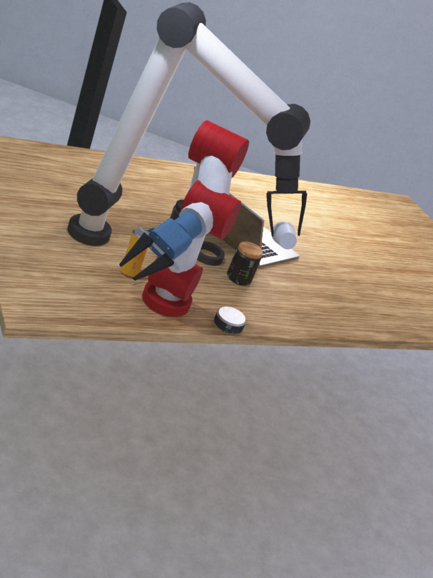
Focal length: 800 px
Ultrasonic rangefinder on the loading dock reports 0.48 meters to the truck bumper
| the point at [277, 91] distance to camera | 5.14 meters. |
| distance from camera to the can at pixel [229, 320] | 2.15 meters. |
